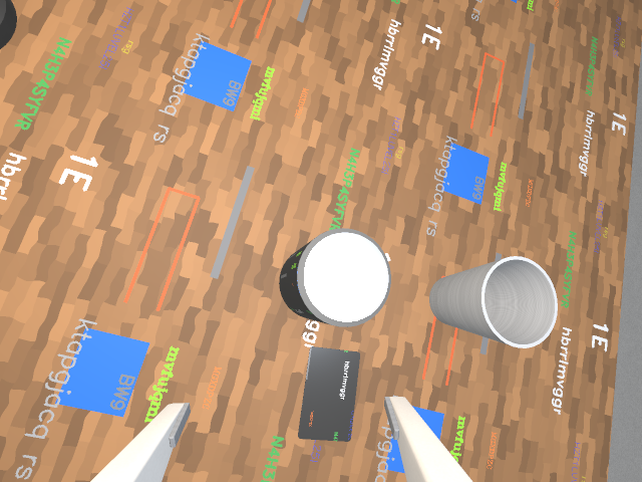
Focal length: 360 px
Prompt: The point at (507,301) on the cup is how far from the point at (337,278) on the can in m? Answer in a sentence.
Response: The distance from the point at (337,278) on the can to the point at (507,301) on the cup is 0.206 m.

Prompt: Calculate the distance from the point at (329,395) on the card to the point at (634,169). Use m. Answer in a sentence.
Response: Between the point at (329,395) on the card and the point at (634,169), the distance is 1.987 m.

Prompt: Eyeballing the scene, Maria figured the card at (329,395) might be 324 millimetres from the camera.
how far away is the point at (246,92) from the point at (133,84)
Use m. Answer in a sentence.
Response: Measured in 3D, the distance from the point at (133,84) to the point at (246,92) is 0.11 m.

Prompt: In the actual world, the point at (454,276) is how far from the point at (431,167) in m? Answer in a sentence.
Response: The direct distance between the point at (454,276) and the point at (431,167) works out to 0.138 m.

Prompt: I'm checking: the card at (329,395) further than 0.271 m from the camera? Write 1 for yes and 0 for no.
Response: 1

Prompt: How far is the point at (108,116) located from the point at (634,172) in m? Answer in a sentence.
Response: From the point at (108,116) to the point at (634,172) it is 2.103 m.

